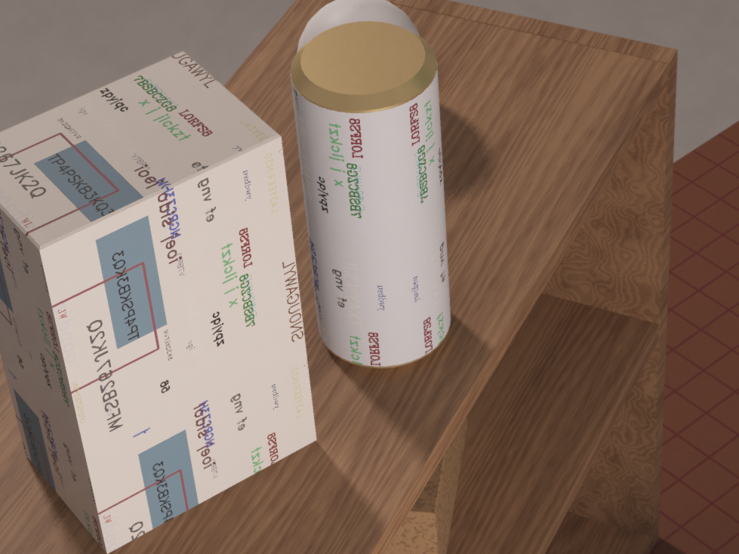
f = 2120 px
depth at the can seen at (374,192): 768 mm
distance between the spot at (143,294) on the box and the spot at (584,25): 2123 mm
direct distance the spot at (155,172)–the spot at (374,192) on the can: 102 mm
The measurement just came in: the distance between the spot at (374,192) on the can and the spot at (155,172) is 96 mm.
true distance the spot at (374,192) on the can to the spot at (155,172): 96 mm
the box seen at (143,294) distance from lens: 671 mm
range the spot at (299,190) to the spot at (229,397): 168 mm
